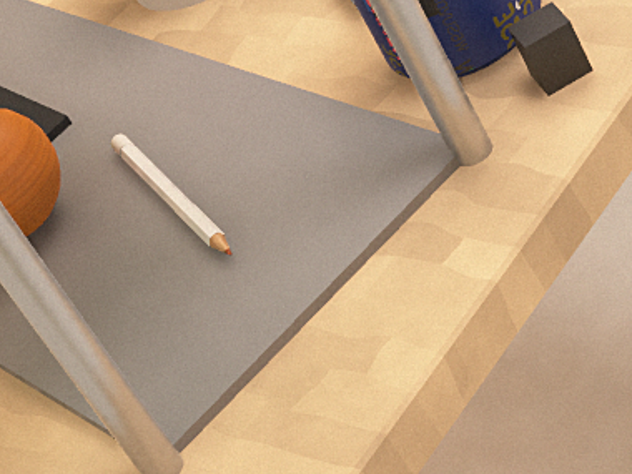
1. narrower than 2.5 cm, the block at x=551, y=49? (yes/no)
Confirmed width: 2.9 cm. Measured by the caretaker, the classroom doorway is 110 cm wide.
No.
